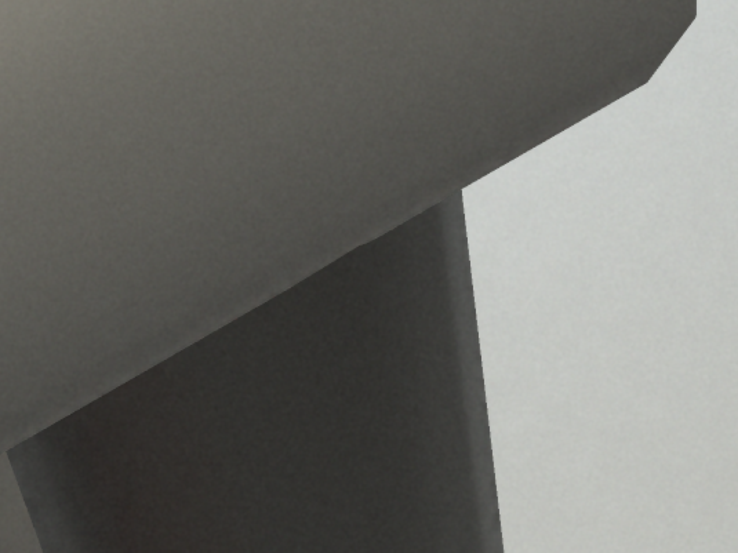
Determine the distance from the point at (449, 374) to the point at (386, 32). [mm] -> 95 millimeters
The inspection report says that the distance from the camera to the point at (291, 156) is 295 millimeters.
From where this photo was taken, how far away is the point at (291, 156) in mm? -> 295 millimeters
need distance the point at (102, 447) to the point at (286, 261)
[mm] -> 57 millimeters
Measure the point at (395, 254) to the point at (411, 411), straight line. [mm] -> 34 millimeters
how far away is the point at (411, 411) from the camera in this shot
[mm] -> 366 millimeters
